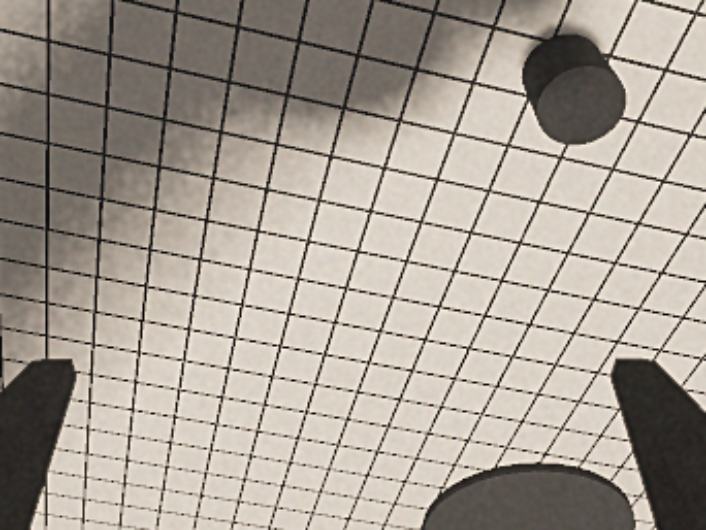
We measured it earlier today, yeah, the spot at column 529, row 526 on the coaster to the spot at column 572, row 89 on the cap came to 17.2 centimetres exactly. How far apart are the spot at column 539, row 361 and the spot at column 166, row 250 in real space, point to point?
10.9 centimetres.

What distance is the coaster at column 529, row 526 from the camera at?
25.4 centimetres.

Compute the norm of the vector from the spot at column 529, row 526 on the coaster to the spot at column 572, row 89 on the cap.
17.2 centimetres.

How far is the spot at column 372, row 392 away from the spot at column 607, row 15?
12.5 centimetres.

